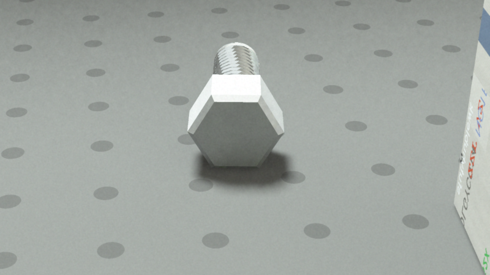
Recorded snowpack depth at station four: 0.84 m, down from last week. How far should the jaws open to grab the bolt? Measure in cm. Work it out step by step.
Depth ≈ 26.2 cm
Opposite edges: (201, 93), (283, 131)
Size in the image = sqrt((283 - 201)^2 + (131 - 93)^2) = 90 px
Focal length ≈ 880 px
Real size = depth * size in the image / focal length = 26.2 * 90 / 880 = 2.7 cm
